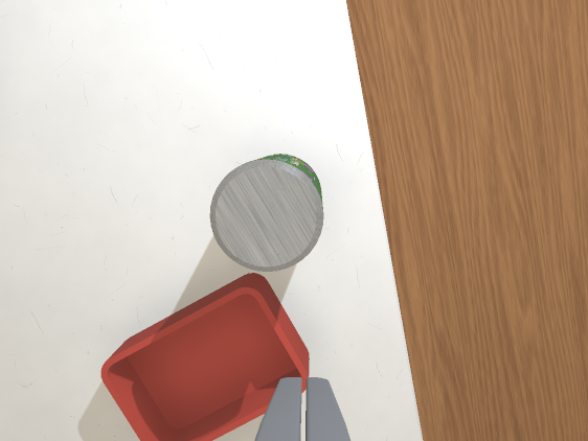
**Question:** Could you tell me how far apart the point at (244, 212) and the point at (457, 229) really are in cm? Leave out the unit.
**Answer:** 100.6

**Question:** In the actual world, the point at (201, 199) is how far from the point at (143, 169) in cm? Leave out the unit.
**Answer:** 5.2

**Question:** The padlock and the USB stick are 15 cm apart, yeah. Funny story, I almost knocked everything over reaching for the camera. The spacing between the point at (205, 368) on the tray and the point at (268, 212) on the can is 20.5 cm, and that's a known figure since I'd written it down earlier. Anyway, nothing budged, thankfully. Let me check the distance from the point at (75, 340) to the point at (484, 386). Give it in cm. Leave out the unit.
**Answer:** 111.7

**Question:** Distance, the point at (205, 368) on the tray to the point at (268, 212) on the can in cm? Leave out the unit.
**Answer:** 20.5

